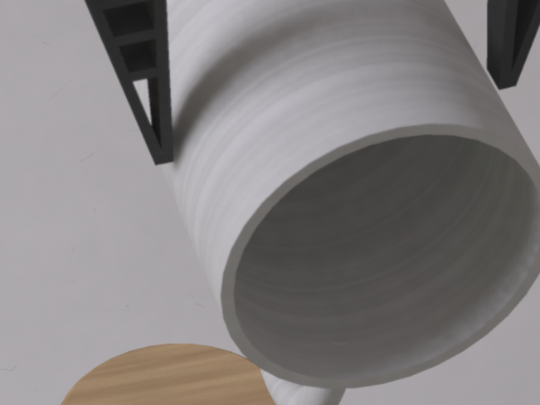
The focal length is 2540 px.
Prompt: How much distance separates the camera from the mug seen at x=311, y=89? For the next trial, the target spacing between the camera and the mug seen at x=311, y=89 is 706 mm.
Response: The depth is 556 mm.

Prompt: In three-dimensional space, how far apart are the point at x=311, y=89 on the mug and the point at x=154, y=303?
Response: About 478 mm, straight-line.

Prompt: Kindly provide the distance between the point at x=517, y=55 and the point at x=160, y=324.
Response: ~446 mm

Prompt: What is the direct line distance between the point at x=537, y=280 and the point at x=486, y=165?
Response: Somewhere around 434 mm.

